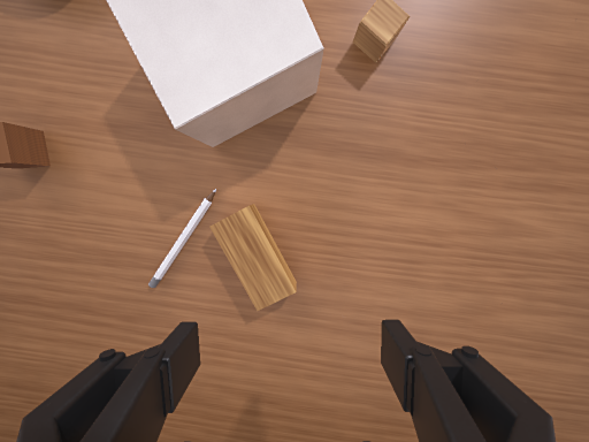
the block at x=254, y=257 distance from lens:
210 millimeters
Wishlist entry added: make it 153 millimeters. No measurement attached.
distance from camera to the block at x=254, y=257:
210 millimeters
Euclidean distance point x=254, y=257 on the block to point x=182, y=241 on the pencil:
73 millimeters
